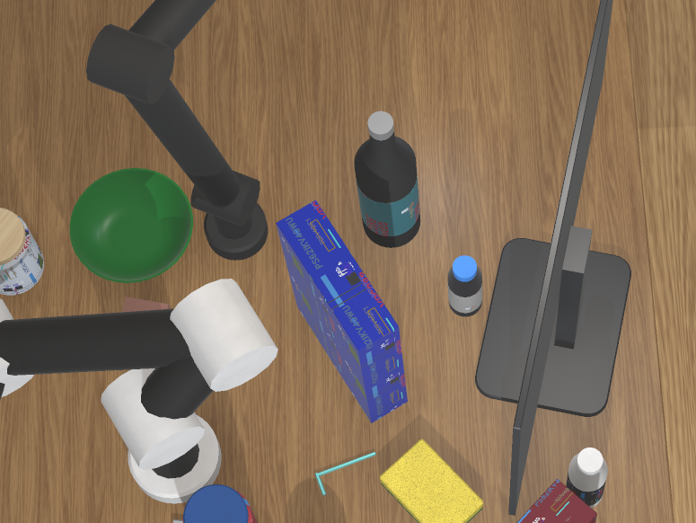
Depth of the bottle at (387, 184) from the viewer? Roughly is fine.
The depth is 2.4 meters.
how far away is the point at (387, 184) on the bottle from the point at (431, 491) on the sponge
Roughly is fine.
I get 0.4 meters.
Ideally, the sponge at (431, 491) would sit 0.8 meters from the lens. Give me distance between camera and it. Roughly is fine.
About 2.4 meters.
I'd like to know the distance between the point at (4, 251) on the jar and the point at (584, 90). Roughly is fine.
roughly 0.8 meters
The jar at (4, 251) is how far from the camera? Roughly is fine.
2.5 meters.
